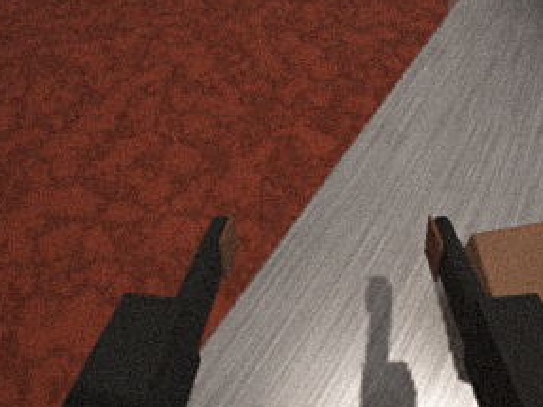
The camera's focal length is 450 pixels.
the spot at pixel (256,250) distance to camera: 124.6 cm.
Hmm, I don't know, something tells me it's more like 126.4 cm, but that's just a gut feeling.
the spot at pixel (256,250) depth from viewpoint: 124.6 cm.
